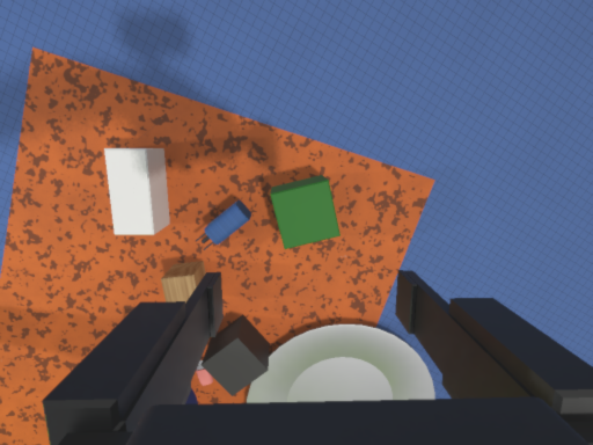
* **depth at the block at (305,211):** 0.329 metres
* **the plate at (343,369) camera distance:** 0.433 metres
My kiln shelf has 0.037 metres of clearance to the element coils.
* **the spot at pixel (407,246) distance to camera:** 0.404 metres
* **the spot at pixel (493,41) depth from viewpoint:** 0.357 metres
